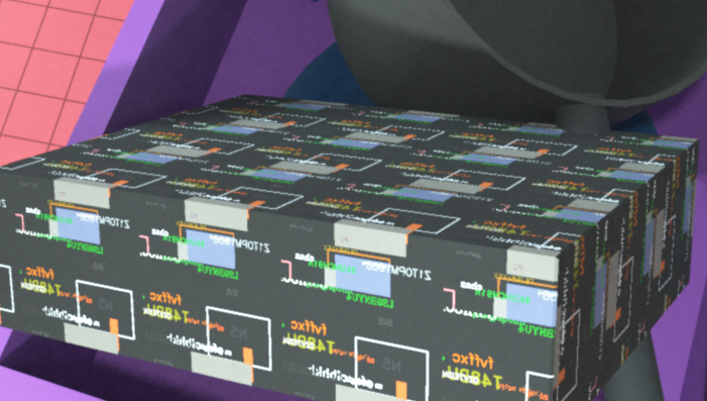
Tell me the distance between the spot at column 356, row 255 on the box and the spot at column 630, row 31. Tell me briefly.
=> It's about 30.4 centimetres.
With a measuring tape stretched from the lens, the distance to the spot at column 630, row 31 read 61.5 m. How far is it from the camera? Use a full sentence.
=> It looks closer to 61.5 centimetres, so I'd double-check that 61.5 m.
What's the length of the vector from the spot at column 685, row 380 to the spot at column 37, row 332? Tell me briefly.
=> 30.9 centimetres
